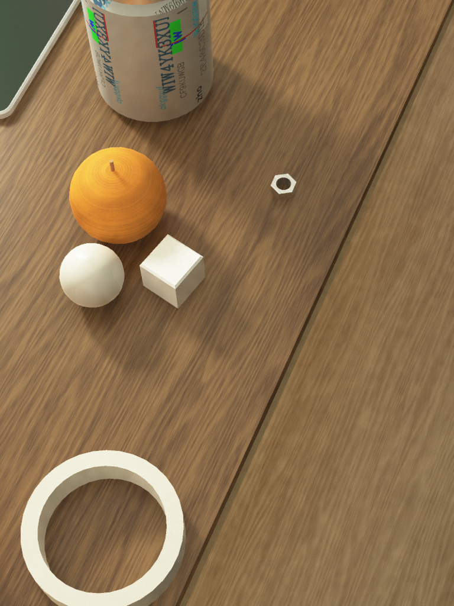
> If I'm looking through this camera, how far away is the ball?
I'd estimate 681 millimetres.
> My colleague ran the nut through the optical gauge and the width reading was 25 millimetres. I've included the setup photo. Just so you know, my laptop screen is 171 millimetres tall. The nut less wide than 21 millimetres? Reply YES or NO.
NO
